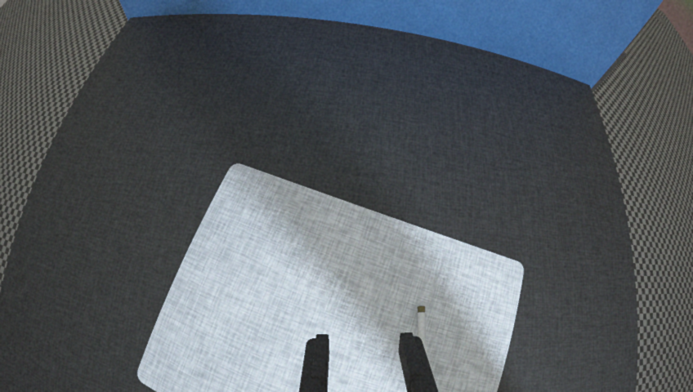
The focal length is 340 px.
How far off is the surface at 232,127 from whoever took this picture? roughly 0.53 m
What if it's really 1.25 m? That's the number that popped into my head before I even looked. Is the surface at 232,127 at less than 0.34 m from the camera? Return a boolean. false
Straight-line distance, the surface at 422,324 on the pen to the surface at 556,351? roughly 0.24 m
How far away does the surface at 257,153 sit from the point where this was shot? roughly 0.51 m
